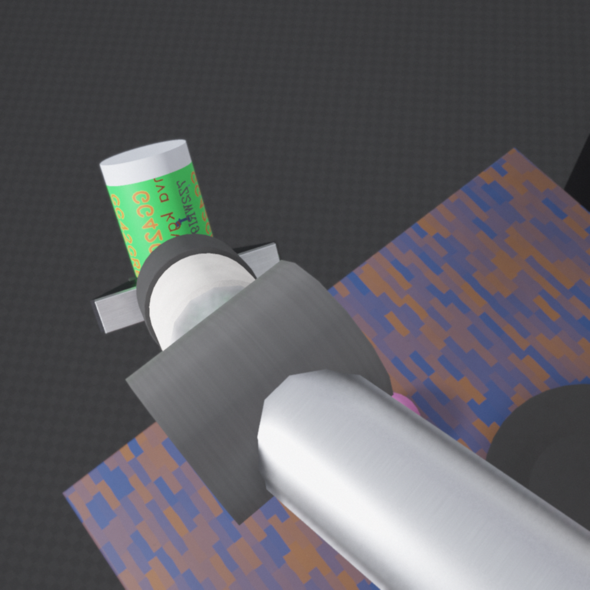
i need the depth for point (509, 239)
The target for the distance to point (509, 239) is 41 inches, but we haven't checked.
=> around 36.8 inches
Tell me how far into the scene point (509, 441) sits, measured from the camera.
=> around 32.3 inches
